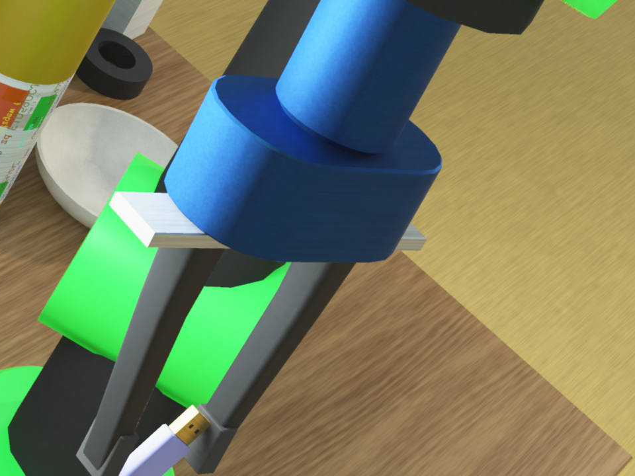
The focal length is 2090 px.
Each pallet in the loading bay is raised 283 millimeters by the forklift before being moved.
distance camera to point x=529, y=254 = 2958 millimeters
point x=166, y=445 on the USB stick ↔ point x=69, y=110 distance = 775 millimeters
